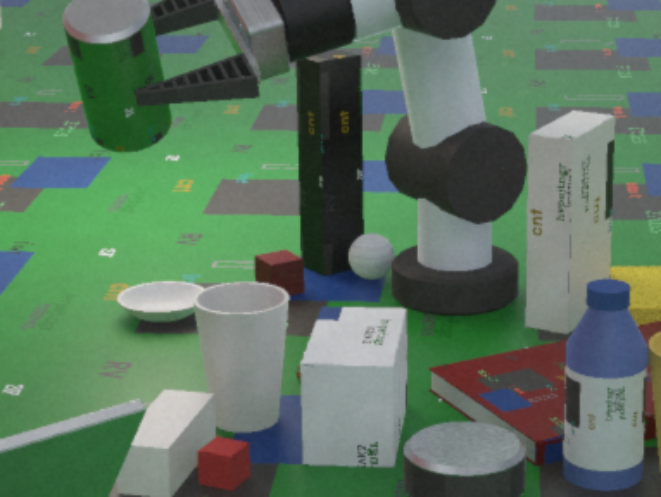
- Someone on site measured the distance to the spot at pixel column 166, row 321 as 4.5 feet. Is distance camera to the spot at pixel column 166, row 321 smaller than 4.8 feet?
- Yes.
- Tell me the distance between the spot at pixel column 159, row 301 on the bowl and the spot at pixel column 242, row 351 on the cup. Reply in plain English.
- 0.9 feet
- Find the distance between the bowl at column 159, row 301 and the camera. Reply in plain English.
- It's 4.6 feet away.
